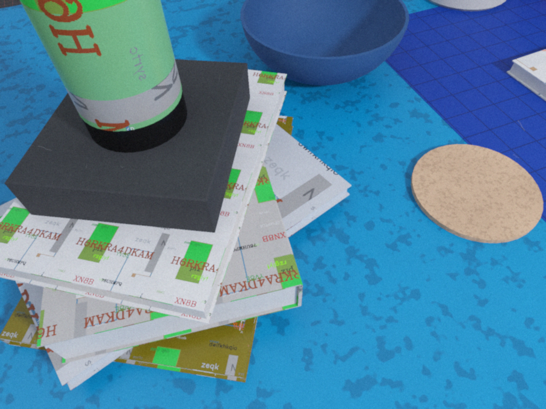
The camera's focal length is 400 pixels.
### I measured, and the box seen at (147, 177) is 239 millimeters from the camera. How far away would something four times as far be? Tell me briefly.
That would be 956 millimeters.

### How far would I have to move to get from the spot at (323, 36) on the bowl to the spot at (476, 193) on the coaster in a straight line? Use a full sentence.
The distance from the spot at (323, 36) on the bowl to the spot at (476, 193) on the coaster is 292 millimeters.

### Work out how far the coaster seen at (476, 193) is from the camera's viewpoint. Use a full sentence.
Measured from the camera, the coaster seen at (476, 193) is 365 millimeters away.

